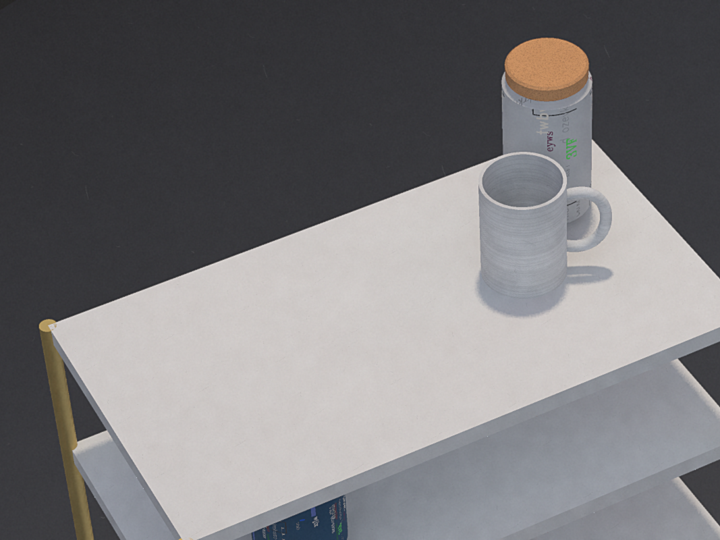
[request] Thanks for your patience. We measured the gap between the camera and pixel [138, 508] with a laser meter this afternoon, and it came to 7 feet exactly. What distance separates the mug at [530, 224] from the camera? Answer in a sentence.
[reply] That's 7 feet.
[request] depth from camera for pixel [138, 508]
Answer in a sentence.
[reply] The camera is 7 feet from pixel [138, 508].
